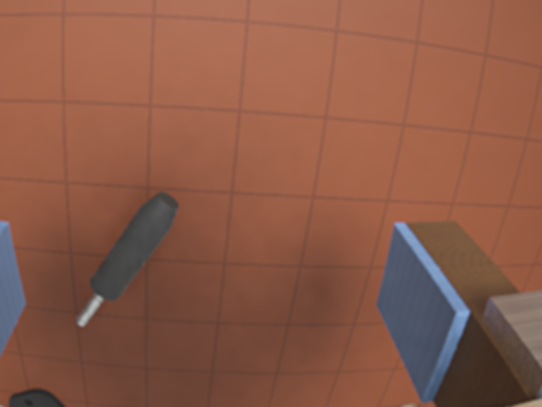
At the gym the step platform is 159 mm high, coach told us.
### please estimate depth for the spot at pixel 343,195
143 mm

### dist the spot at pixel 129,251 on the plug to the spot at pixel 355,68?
82 mm

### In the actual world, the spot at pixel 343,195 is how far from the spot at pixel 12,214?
103 mm

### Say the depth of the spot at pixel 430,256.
79 mm

